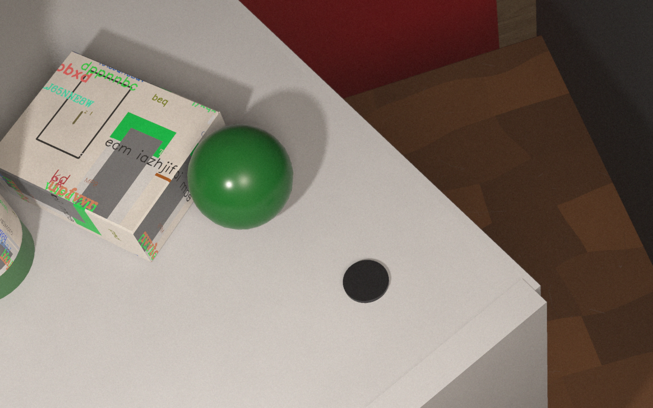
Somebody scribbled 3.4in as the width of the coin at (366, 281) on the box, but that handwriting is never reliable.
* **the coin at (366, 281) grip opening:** 0.8in
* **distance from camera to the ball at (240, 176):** 19.1in
